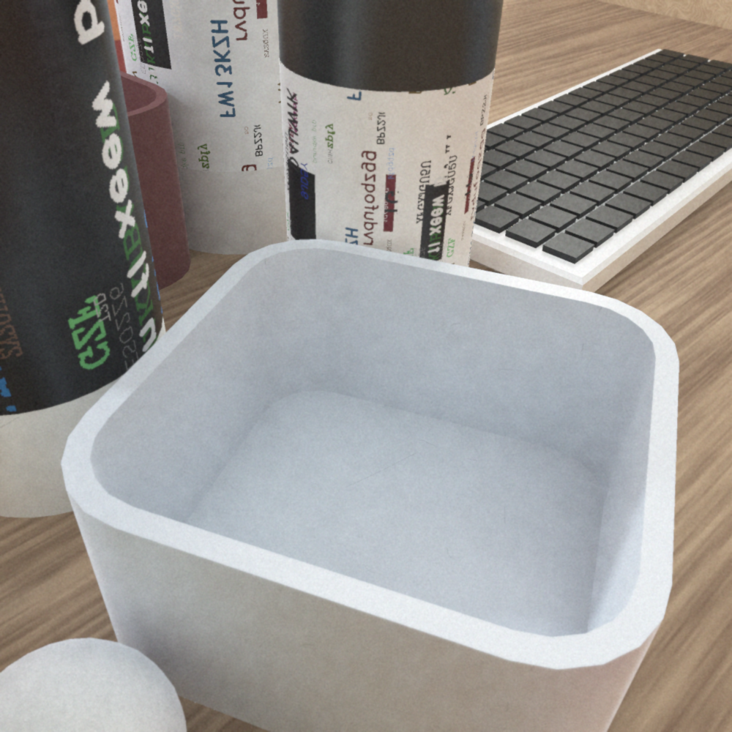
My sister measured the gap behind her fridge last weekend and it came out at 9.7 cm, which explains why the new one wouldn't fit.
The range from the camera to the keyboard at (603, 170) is 37.8 cm.
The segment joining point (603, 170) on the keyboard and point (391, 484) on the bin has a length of 23.8 cm.
